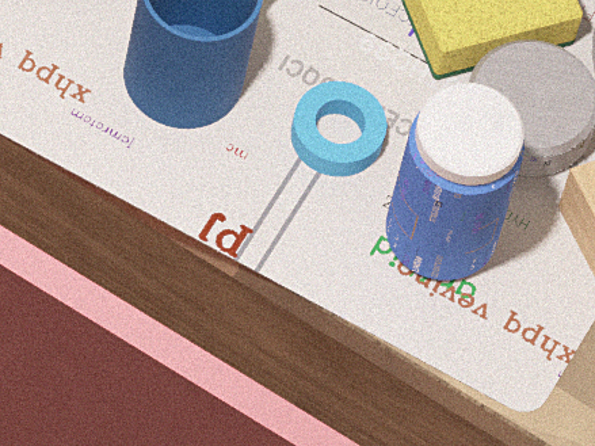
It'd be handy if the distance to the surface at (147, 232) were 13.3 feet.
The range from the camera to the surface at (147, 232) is 17.5 feet.
